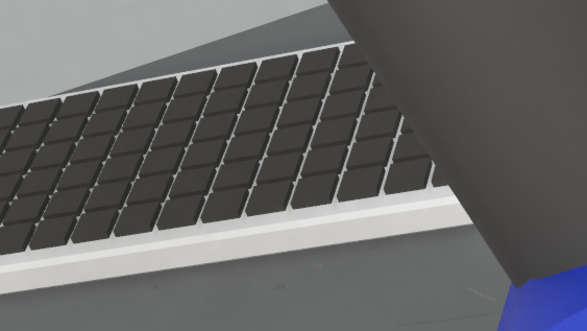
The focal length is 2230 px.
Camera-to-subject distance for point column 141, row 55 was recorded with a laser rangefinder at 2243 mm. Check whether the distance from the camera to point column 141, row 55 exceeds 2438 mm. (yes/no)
No.
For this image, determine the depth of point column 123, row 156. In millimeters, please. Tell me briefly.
761 mm from the camera.
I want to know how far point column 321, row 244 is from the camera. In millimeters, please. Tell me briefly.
698 mm from the camera.
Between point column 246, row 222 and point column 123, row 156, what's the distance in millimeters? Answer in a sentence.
I get 74 mm.
